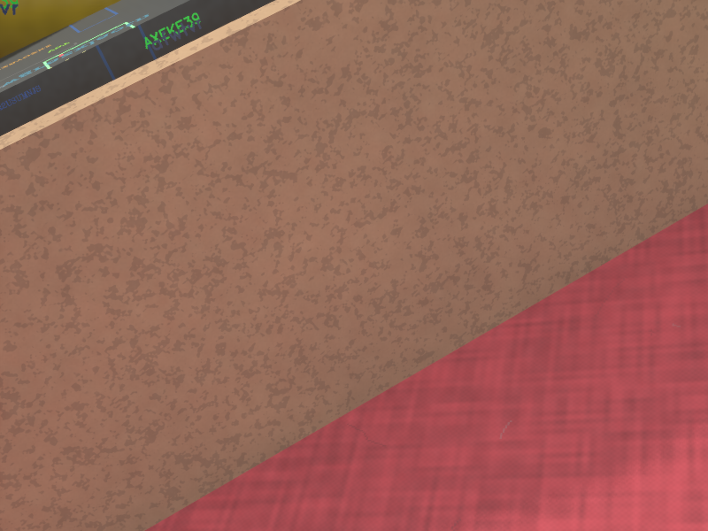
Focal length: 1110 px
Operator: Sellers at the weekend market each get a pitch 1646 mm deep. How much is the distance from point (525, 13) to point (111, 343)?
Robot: 134 mm
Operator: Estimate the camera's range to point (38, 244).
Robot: 256 mm
